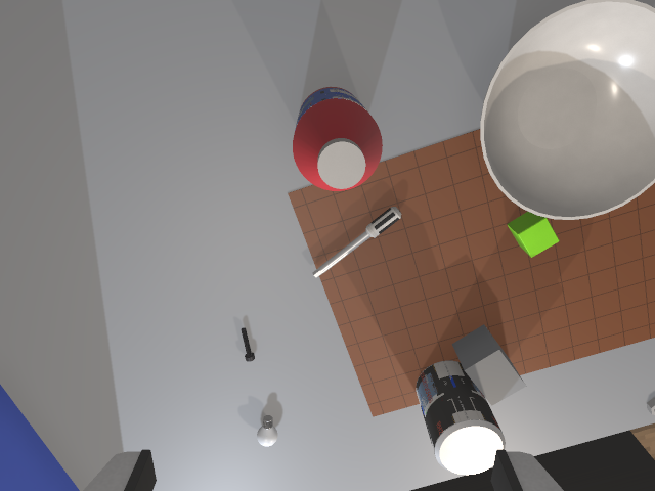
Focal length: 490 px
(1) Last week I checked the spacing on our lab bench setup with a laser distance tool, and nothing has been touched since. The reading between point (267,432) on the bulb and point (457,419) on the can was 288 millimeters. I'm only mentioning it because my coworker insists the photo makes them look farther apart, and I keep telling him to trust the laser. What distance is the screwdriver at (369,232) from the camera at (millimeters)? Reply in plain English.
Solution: The camera is 623 mm from the screwdriver at (369,232).
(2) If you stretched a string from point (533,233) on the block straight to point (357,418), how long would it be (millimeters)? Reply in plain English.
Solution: I get 384 mm.
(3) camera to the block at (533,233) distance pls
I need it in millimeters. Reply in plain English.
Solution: It's 607 mm away.
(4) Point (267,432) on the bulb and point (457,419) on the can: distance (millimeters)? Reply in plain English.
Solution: It comes to 288 mm.
